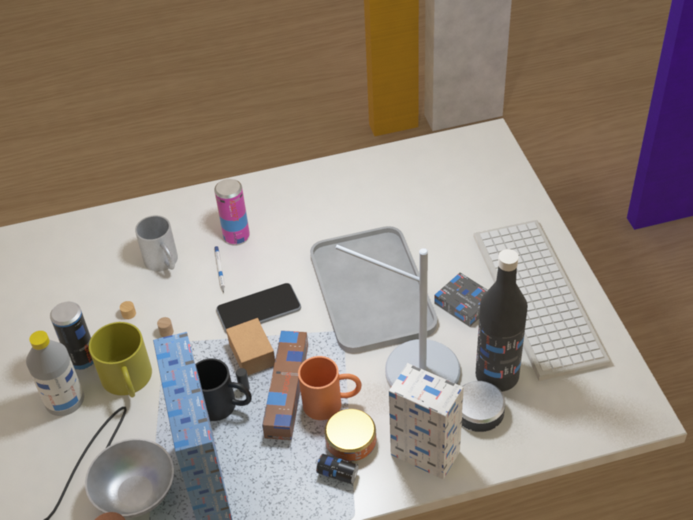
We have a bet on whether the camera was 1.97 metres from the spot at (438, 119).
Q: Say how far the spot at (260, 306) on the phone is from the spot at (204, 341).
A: about 0.12 metres
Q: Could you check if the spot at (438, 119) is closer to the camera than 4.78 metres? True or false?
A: true
